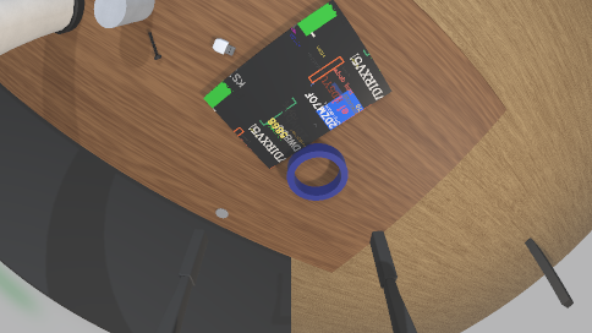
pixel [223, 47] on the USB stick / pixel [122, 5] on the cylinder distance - 15 centimetres
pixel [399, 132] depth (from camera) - 42 centimetres
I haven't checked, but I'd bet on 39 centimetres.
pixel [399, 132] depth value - 42 centimetres
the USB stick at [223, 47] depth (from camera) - 34 centimetres
